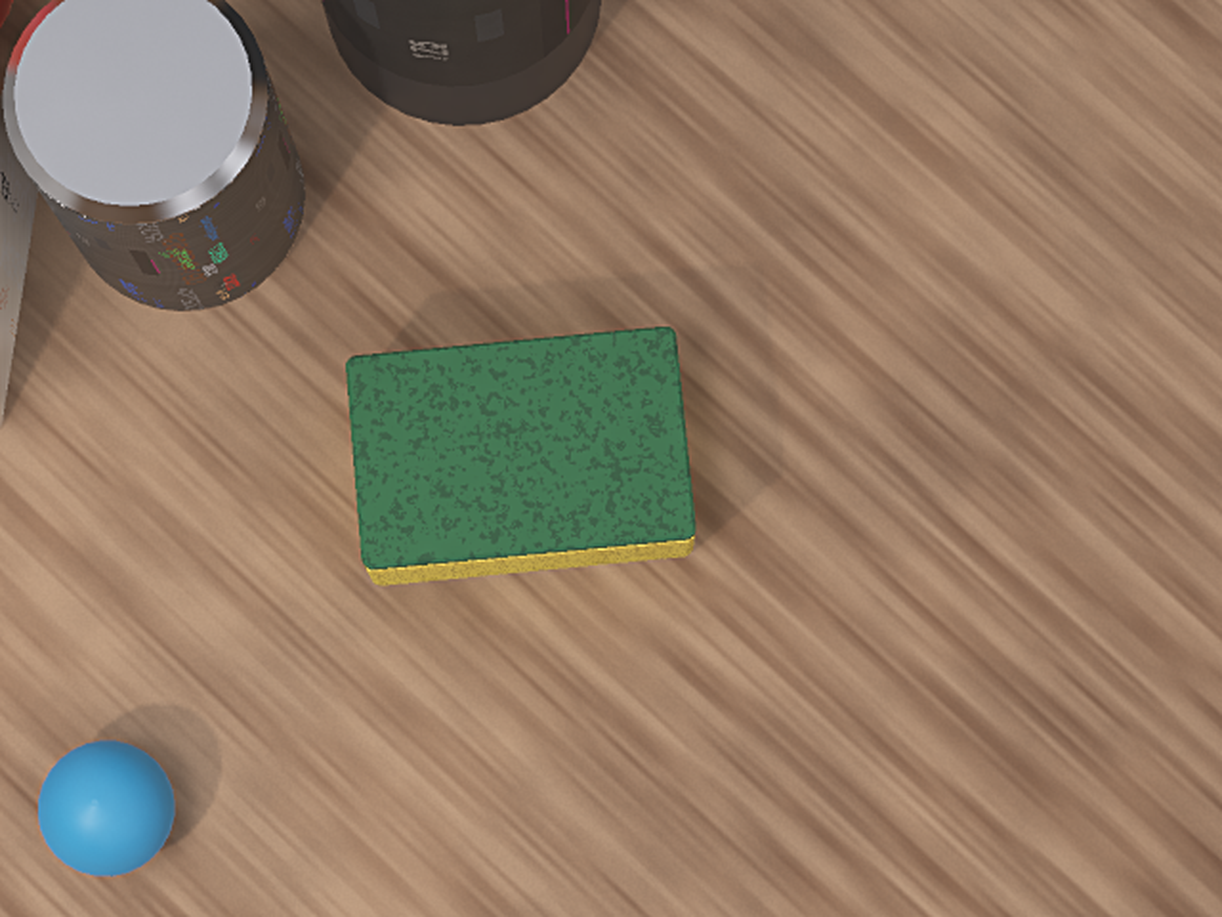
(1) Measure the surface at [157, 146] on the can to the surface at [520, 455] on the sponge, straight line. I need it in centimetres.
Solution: About 14.2 centimetres
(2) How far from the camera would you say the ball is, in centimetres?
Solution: About 87 centimetres
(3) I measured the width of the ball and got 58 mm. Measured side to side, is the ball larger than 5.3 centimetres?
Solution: Yes
